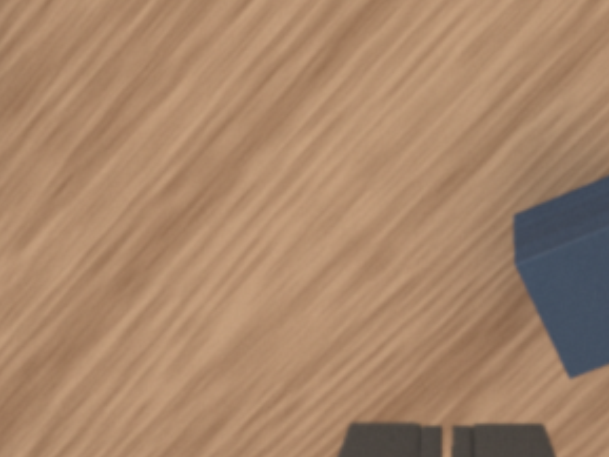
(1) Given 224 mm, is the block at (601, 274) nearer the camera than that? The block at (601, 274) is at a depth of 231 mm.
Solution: Nope
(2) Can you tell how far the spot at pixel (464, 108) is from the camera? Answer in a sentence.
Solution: Along the camera's viewing axis, the spot at pixel (464, 108) is 252 mm out.
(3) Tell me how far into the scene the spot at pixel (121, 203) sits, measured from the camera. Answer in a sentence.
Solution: The distance from the camera to the spot at pixel (121, 203) is 272 mm.
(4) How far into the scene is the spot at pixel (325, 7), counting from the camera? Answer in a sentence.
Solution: The depth of the spot at pixel (325, 7) is 248 mm.
